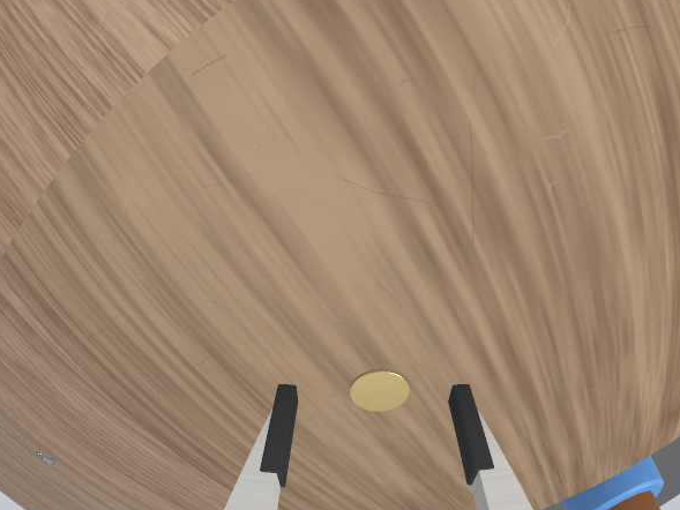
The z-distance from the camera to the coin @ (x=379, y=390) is 14 centimeters.
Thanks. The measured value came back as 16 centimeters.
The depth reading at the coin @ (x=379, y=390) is 16 centimeters.
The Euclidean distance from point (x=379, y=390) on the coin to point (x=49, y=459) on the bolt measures 33 centimeters.
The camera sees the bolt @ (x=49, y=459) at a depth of 24 centimeters.
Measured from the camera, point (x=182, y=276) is 14 centimeters away.
